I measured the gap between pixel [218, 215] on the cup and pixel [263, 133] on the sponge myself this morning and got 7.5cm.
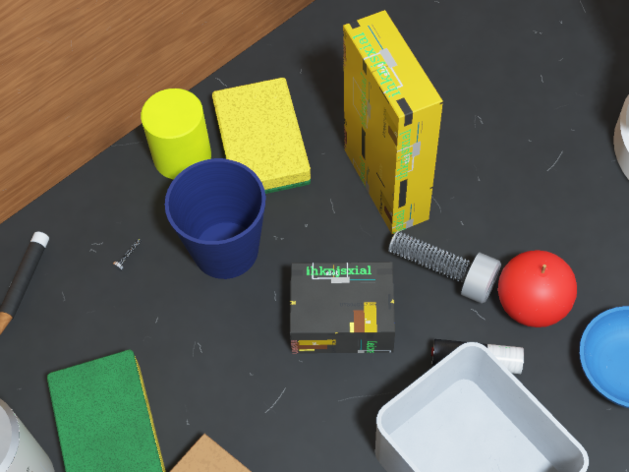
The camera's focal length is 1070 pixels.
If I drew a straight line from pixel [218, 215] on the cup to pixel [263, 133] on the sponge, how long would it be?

7.5cm.

